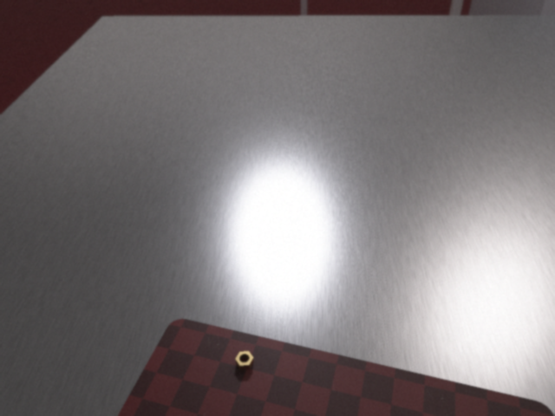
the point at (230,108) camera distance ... 757 mm.
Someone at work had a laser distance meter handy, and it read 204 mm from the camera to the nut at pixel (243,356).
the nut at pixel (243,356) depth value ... 204 mm.
